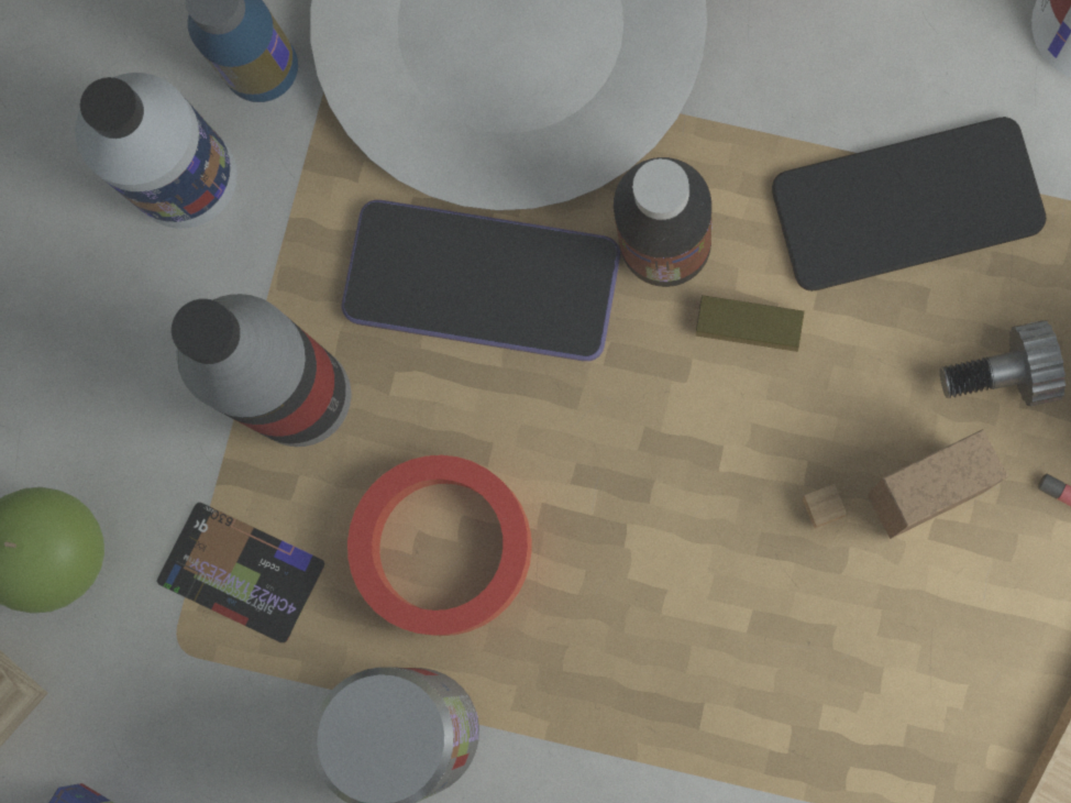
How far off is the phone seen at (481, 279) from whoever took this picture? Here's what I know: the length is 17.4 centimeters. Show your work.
Physical size = 17.4 cm (from the question)
Endpoints: (351, 259), (611, 301)
Size in pixels = sqrt((611 - 351)**2 + (301 - 259)**2) = 263 px
Focal length ~ 1680 px
Distance from the camera = focal length * physical size / size in pixels = 1680 * 17.4 / 263 = 111.1 cm
